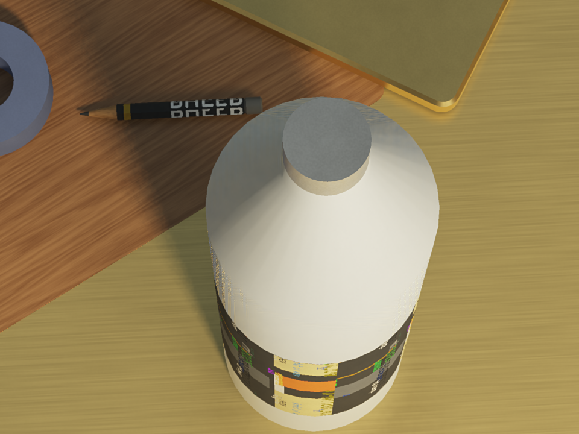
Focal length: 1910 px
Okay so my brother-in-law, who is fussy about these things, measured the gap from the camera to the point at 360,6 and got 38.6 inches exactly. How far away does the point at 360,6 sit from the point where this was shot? 38.6 inches
